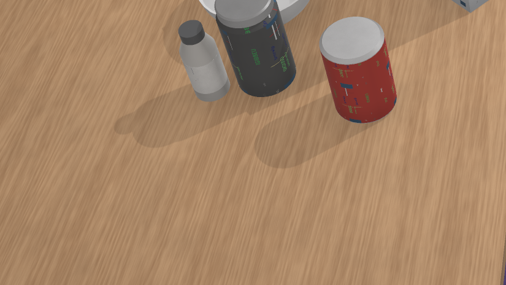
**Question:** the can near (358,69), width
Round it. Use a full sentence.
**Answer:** The width across the can near (358,69) works out to 3 inches.

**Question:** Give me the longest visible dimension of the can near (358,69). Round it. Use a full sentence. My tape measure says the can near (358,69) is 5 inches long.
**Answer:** The true length of the can near (358,69), not its pixel size, is 5 inches.

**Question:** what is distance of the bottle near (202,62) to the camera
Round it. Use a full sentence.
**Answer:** The camera sees the bottle near (202,62) at a depth of 51 inches.

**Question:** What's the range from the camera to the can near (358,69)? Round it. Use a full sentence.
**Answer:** The can near (358,69) is at a depth of 47 inches.

